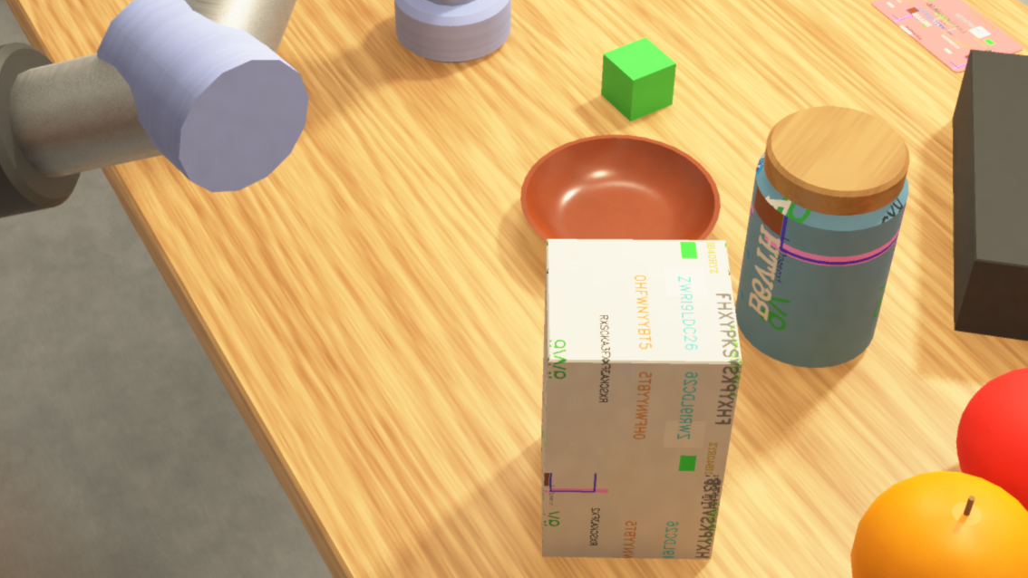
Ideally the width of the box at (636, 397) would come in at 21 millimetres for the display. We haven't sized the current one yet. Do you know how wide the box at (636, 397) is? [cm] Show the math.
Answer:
Distance ≈ 61.4 cm
Opposite edges: (542, 397), (735, 400)
Size in the image = sqrt((735 - 542)^2 + (400 - 397)^2) = 193 px
Focal length ≈ 1540 px
Real size = distance * size in the image / focal length = 61.4 * 193 / 1540 = 7.7 cm
